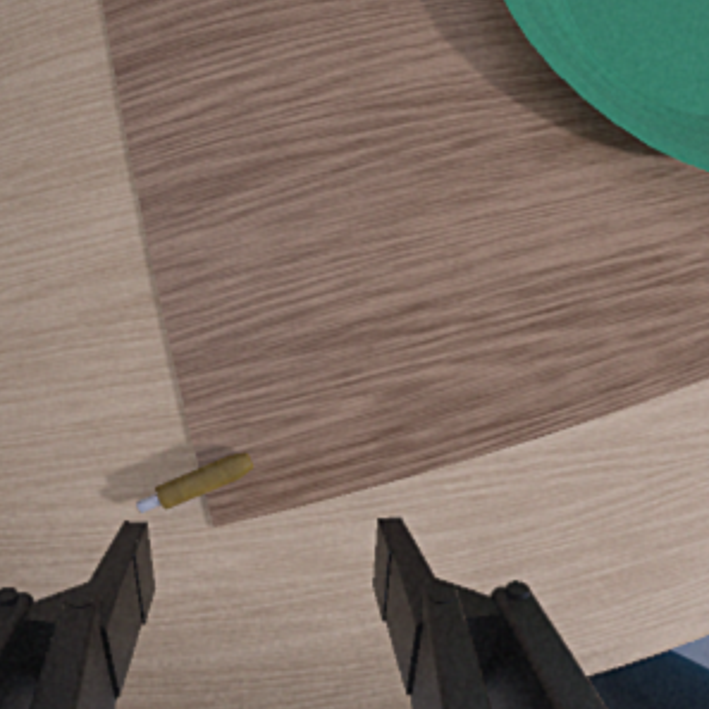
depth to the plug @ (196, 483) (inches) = 9.1
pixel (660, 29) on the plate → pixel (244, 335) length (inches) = 11.8
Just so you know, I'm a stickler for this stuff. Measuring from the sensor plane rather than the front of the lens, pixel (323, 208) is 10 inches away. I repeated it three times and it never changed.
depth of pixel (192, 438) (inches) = 9.2
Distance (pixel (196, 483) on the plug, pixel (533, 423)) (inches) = 5.4
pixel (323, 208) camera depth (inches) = 10
